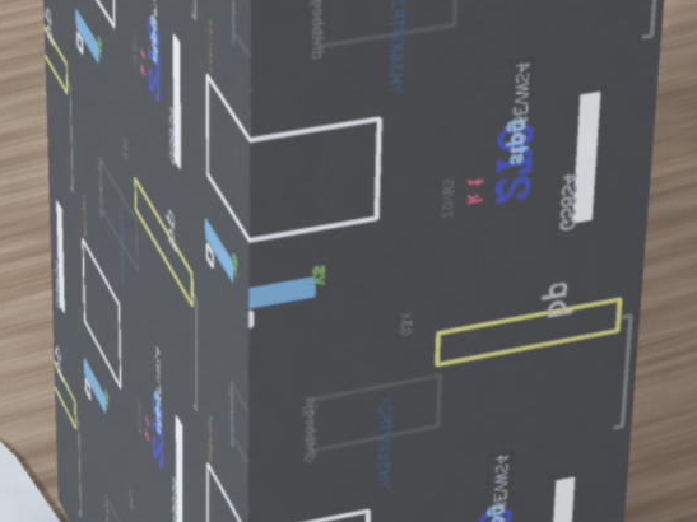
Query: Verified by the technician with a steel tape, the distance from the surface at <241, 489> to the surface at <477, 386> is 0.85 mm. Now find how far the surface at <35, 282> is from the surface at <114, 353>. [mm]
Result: Around 119 mm.
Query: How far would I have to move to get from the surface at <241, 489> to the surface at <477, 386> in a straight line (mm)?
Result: About 35 mm, going by the photo. Is 0.85 mm a typo?
